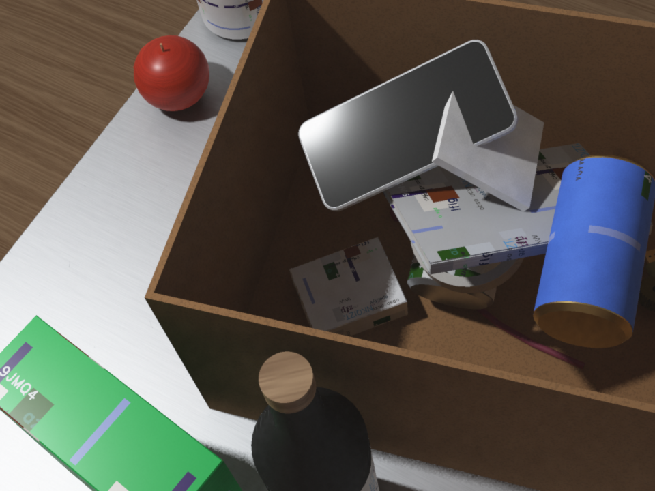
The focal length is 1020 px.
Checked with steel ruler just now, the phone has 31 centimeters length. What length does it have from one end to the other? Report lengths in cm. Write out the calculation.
Physical size ≈ 31.0 cm (as stated)
No estimate is needed, so the answer is 31.0 cm.
